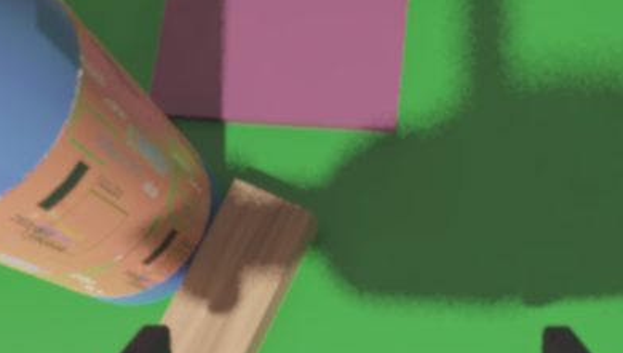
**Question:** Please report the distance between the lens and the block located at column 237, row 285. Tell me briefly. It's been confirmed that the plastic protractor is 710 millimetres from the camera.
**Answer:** 226 millimetres or so.

